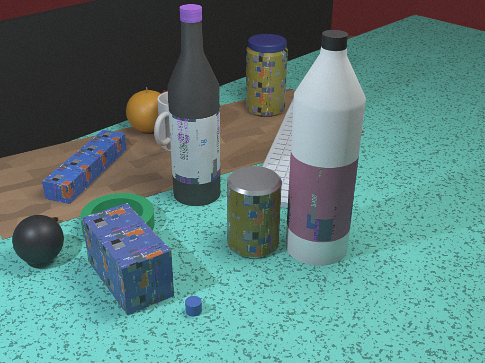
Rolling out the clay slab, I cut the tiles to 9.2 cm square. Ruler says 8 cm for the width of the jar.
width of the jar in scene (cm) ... 8
